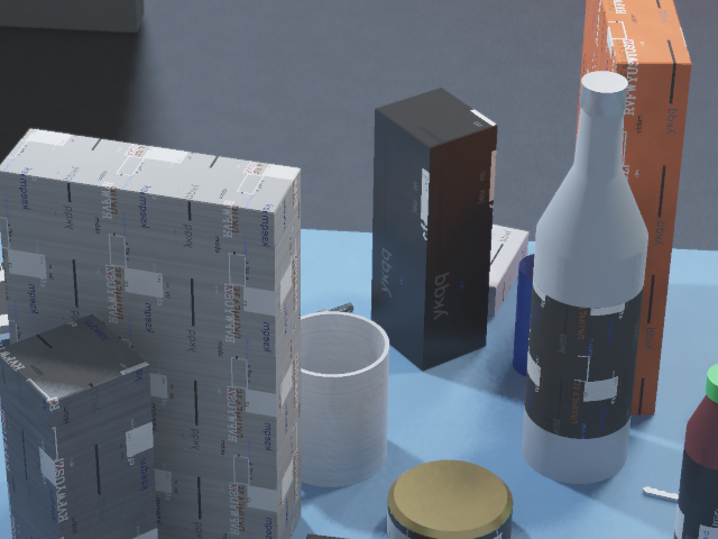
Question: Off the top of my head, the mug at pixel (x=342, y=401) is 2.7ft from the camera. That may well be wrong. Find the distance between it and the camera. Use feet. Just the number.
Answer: 5

